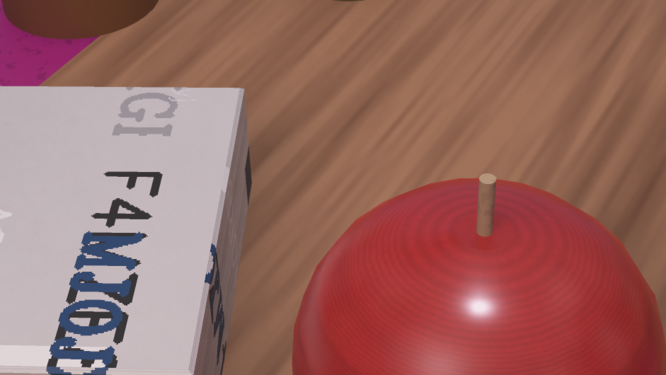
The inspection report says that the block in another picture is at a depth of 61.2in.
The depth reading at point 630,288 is 8in.
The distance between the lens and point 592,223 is 8.3in.
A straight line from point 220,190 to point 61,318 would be 1.7in long.
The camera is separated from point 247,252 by 11.1in.
